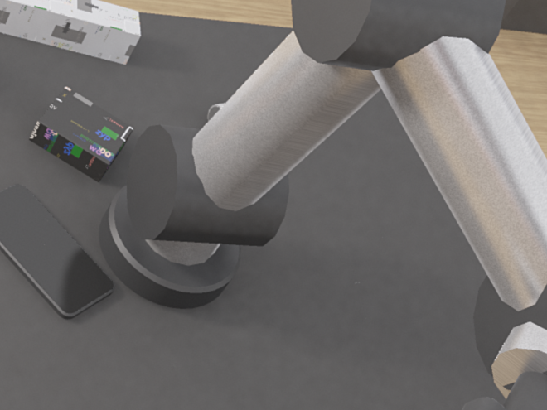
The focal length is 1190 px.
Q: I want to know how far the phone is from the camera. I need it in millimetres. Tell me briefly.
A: Close to 1109 mm.
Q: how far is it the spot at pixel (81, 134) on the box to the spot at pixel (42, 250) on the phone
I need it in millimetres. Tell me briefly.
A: My estimate is 145 mm.
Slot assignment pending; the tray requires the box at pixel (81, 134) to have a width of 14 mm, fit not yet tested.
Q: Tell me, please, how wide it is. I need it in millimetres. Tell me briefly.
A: About 83 mm across.
